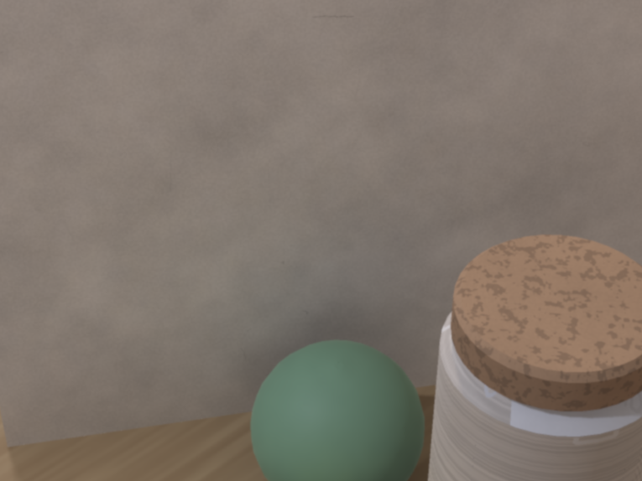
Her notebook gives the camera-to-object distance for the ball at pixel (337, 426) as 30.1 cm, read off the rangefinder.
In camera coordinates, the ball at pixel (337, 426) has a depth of 30.1 cm.
